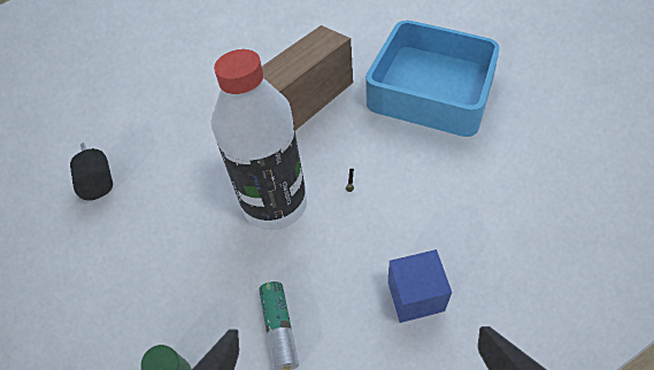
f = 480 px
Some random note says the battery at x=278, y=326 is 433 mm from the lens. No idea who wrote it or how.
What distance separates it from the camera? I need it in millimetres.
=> 325 mm
